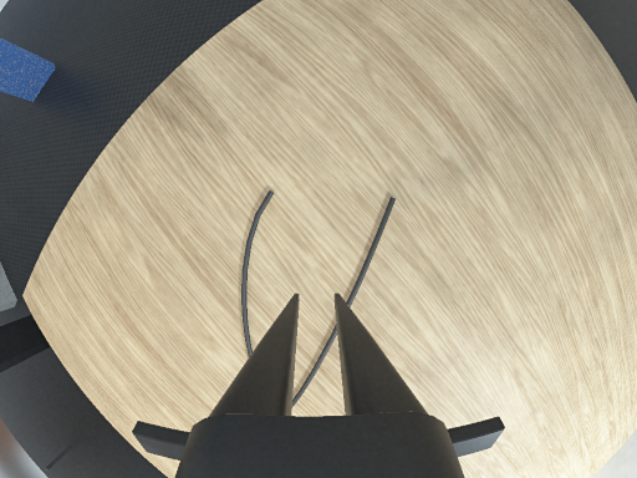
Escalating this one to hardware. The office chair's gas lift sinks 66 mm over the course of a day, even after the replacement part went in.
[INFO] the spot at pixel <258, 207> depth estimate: 254 mm
